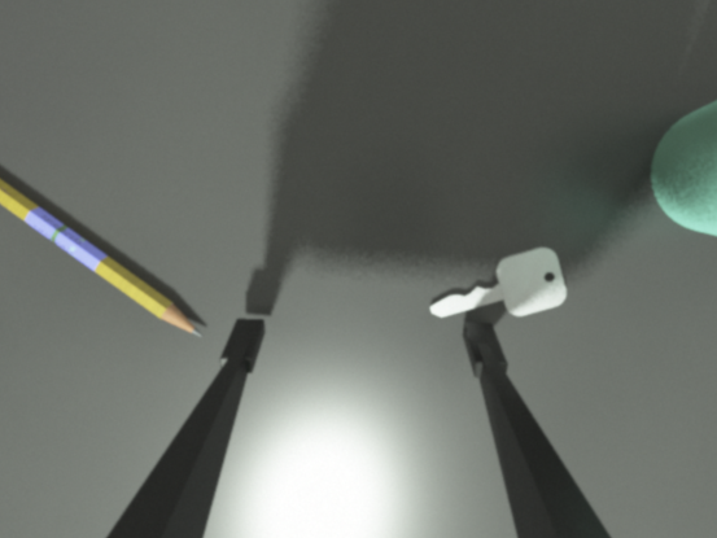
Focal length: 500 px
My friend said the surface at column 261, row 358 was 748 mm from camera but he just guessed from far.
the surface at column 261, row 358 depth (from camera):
204 mm.
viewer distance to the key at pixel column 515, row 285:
190 mm.
